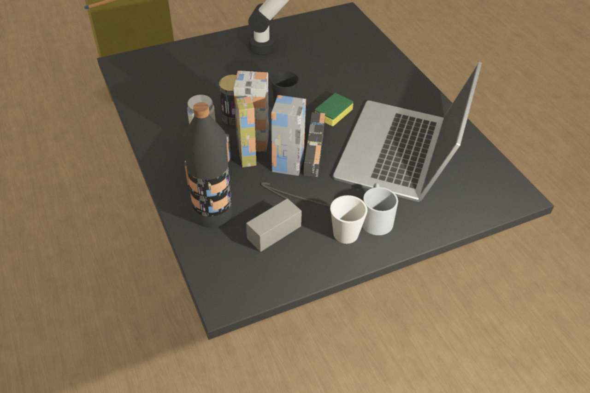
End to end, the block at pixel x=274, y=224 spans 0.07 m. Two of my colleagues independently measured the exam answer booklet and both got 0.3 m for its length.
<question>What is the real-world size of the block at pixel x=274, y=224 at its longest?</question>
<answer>0.07 m</answer>
